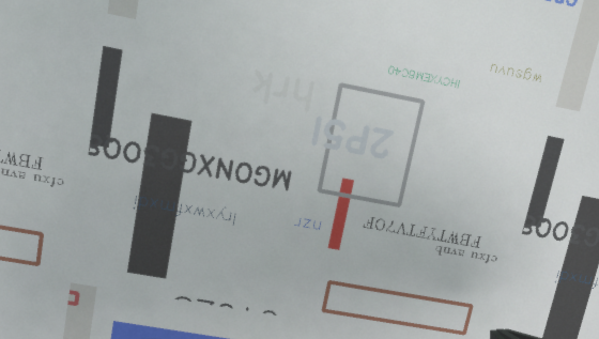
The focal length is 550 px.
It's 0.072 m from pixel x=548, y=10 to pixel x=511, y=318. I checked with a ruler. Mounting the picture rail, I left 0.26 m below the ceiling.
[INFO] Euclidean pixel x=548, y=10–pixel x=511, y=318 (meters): 0.072
